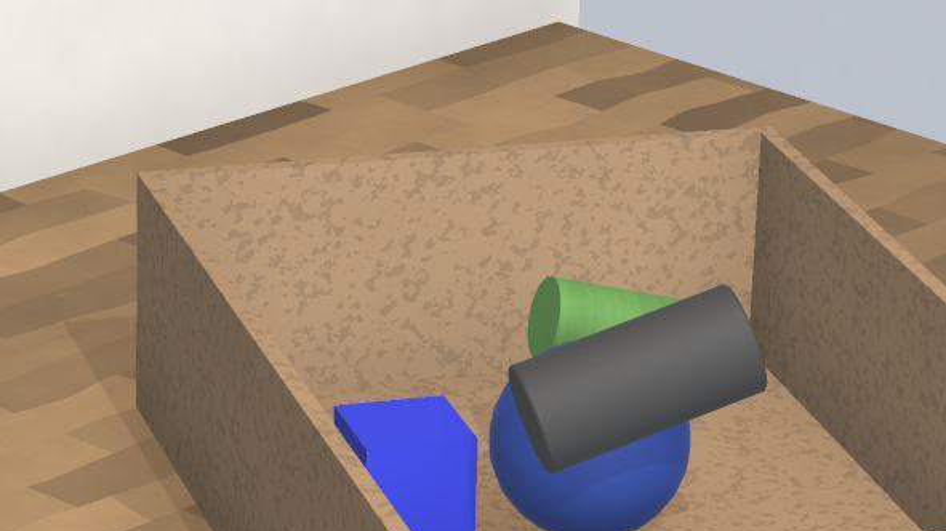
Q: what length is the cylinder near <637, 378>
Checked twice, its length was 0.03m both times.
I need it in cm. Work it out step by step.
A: Physical span = 3.0 cm (your figure)
Answer: 3.0 cm
